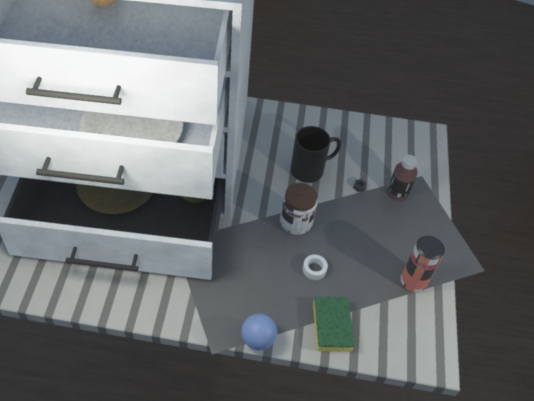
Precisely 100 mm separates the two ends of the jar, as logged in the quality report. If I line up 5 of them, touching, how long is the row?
500 mm
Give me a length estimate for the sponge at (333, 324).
93 mm
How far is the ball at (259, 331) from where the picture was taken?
1055 mm
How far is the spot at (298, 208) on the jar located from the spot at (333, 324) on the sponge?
211 mm
